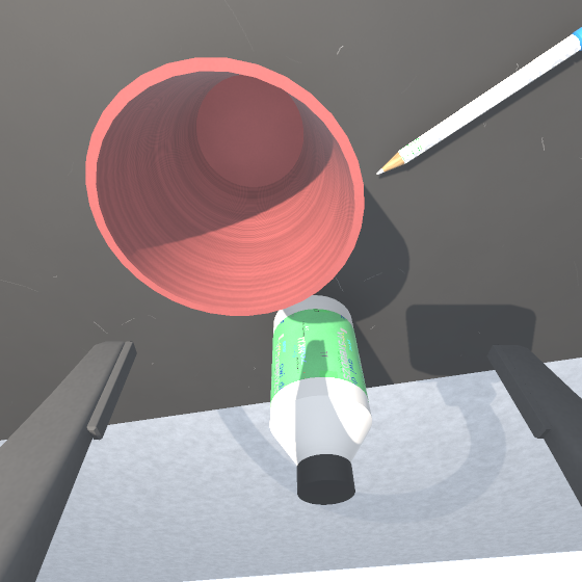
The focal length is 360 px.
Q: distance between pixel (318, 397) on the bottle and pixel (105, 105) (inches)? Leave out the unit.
7.4

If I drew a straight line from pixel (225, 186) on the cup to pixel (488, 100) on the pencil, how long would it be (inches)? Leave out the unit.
5.5

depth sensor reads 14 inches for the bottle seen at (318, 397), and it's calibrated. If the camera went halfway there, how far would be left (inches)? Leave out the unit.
7

